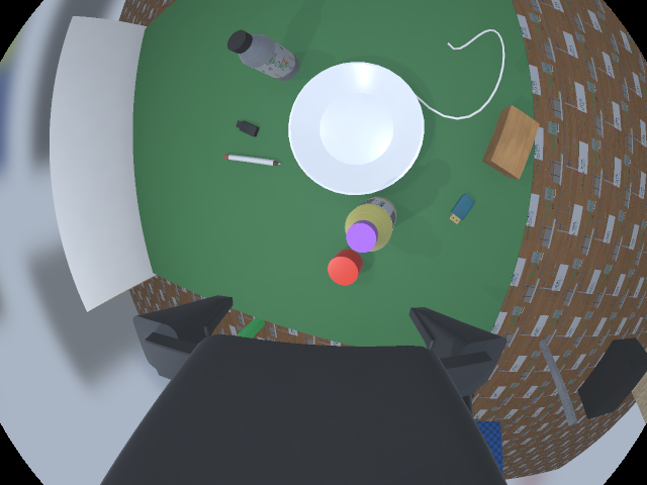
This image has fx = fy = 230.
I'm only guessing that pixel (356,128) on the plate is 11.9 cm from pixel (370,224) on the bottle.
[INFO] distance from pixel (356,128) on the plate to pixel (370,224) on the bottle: 15.2 cm
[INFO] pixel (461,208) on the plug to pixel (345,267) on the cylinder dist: 18.1 cm
